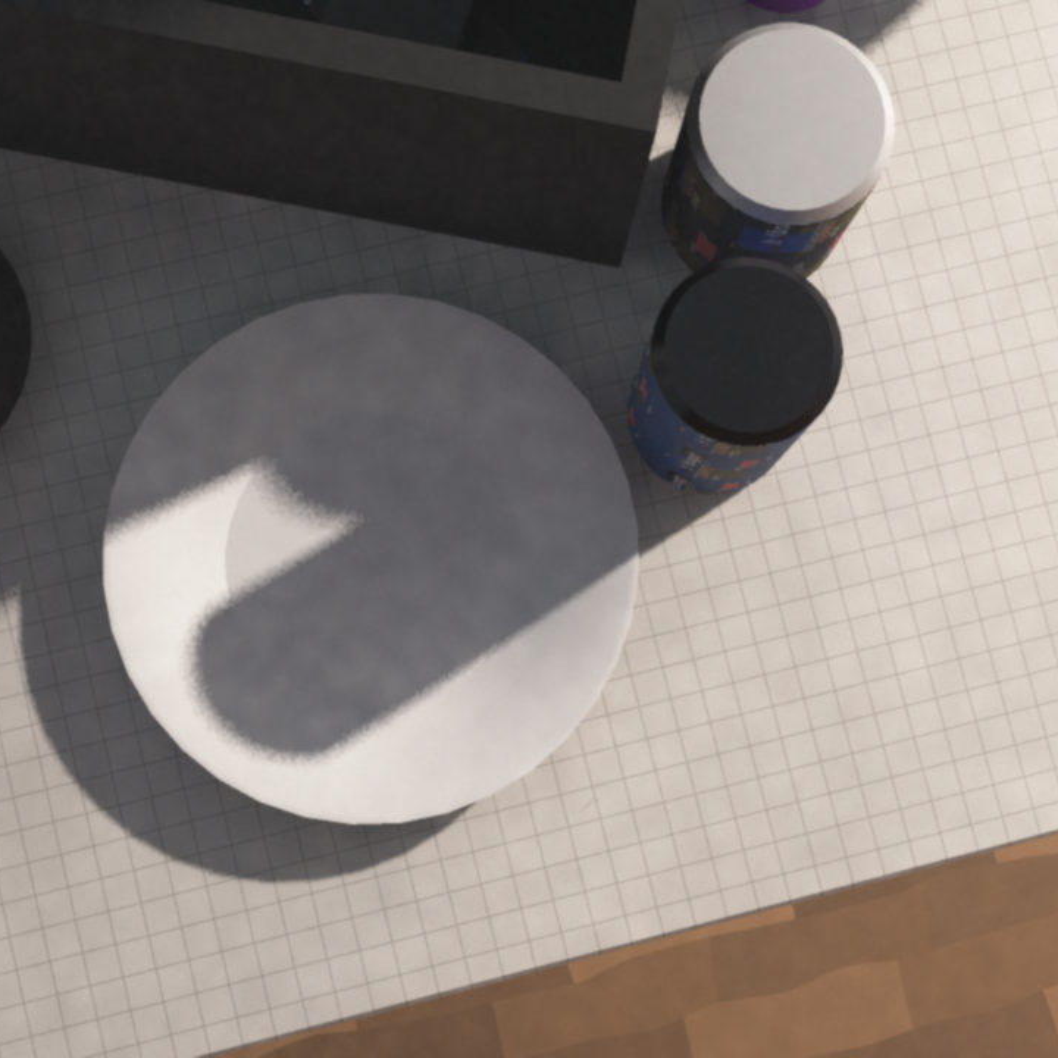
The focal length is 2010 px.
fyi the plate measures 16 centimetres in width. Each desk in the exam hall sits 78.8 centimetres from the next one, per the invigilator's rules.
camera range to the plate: 61.9 centimetres
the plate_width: 16 centimetres
